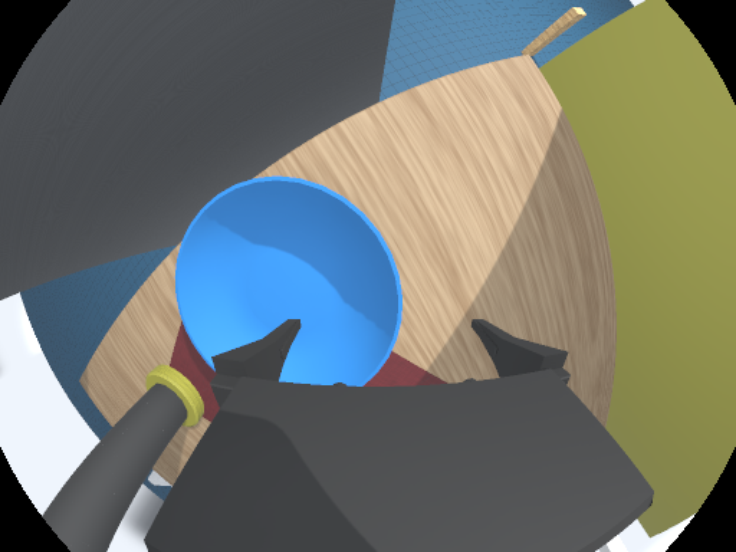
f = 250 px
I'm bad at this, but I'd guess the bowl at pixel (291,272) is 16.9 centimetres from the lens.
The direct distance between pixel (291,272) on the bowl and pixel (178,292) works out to 10.1 centimetres.
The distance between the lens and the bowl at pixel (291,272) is 20.2 centimetres.
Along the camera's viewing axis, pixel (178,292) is 16.8 centimetres out.
